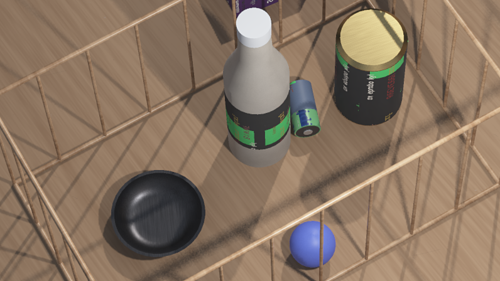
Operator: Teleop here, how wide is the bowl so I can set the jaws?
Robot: ~0.3 ft
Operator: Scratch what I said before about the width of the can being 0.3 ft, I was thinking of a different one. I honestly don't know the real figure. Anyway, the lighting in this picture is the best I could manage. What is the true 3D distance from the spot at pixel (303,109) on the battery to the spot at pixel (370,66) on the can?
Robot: ~0.4 ft
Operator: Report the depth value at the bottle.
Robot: ~5.5 ft
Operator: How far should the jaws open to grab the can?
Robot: ~0.2 ft
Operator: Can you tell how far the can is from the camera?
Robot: ~5.6 ft
